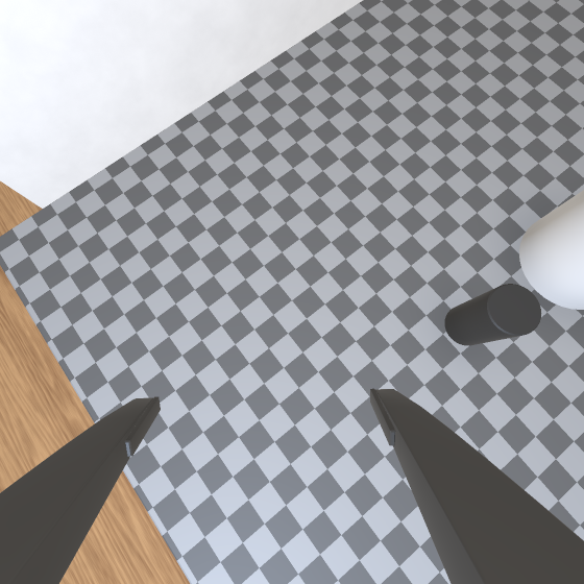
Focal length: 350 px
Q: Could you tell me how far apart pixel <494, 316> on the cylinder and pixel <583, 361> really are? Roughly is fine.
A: 0.13 m.
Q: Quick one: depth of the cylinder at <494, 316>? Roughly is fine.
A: 0.22 m.
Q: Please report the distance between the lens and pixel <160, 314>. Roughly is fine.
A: 0.29 m.
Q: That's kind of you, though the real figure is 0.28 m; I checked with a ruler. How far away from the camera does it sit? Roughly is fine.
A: 0.28 m.
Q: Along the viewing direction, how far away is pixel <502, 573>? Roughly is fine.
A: 0.06 m.
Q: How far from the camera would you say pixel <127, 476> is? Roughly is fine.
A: 0.25 m.
